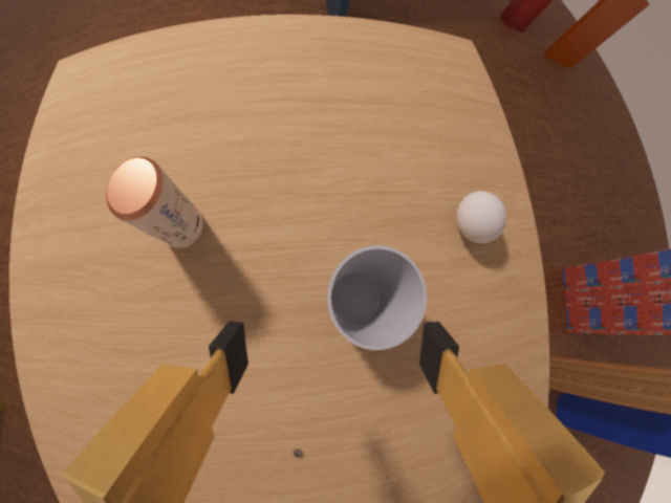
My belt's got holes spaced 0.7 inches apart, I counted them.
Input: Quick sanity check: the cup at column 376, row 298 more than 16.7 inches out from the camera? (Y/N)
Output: N.
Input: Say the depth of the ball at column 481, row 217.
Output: 12.5 inches.
